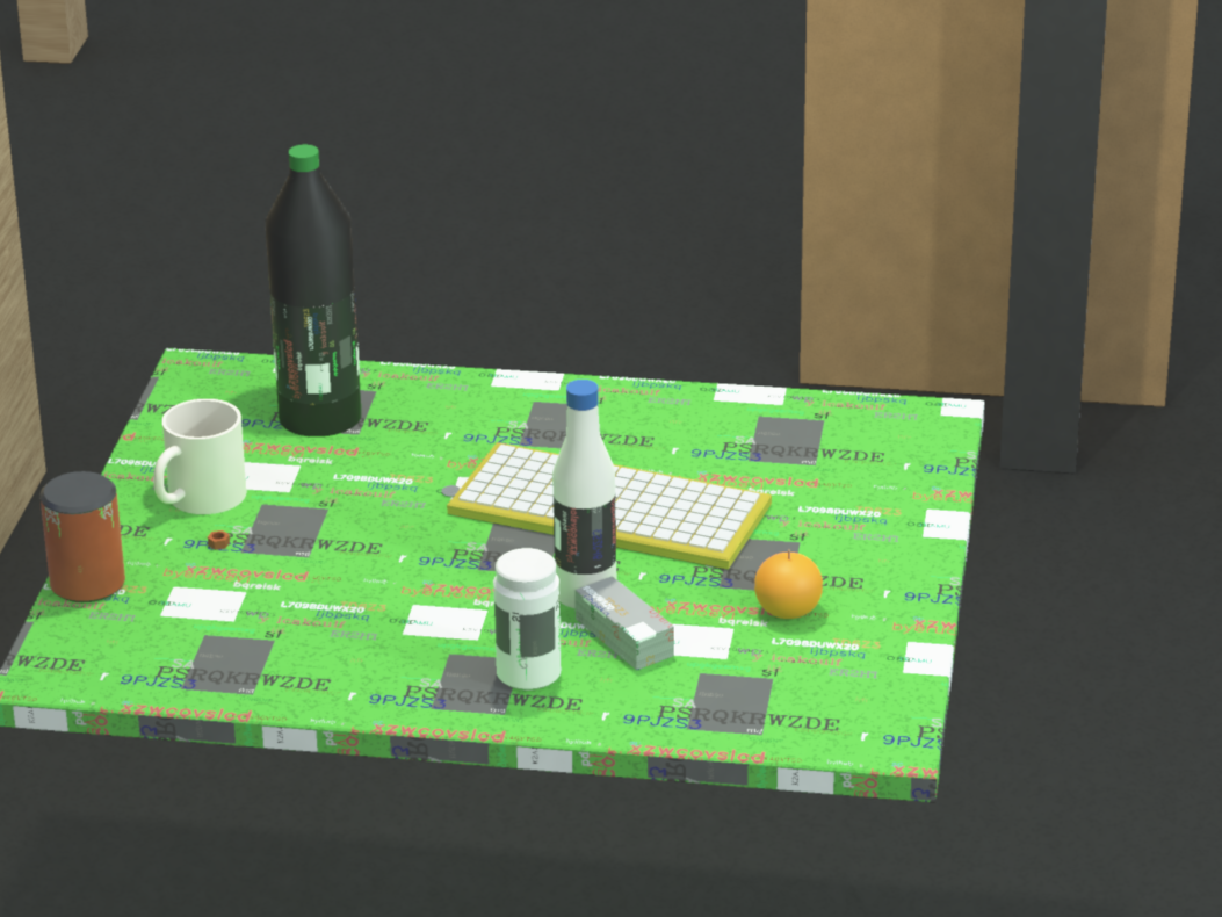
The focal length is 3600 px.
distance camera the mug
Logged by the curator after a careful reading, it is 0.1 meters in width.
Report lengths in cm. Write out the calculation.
True size ≈ 10.0 cm (as stated)
Edges: (160, 456), (243, 456)
Apparent size = 243 − 160 = 83 px
Distance = focal length × true size / apparent size = 3600 × 10.0 / 83 = 433.7 cm
